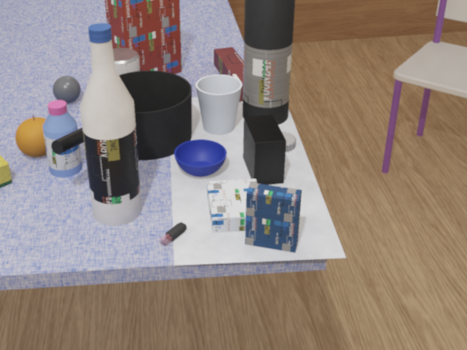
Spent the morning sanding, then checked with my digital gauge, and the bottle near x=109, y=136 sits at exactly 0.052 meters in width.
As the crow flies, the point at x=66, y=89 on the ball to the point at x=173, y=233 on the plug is 0.344 meters.
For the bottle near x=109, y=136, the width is 0.052 meters.
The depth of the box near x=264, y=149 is 0.725 meters.
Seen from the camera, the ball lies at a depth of 0.923 meters.
